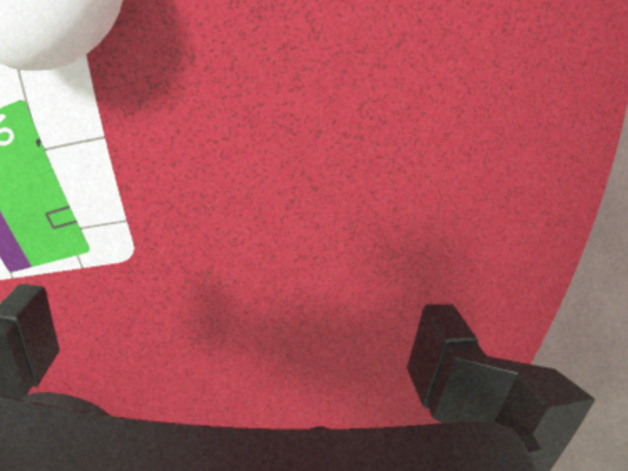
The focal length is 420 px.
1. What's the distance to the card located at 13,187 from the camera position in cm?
16.1
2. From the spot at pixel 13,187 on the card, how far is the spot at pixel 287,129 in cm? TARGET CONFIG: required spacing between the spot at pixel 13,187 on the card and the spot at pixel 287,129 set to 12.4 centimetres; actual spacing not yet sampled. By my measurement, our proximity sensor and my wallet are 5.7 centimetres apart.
13.4
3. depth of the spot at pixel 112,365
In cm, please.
24.5
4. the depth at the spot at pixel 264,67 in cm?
16.7
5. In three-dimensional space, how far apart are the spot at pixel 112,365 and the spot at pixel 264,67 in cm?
20.8
